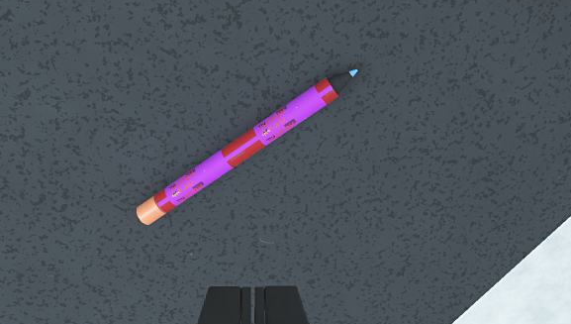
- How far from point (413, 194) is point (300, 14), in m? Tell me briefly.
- Roughly 0.134 m.
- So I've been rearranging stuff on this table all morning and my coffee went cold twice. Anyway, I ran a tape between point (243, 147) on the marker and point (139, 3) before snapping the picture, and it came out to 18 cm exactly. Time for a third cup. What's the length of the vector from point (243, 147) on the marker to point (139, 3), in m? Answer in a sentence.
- That's given as 0.18 m.
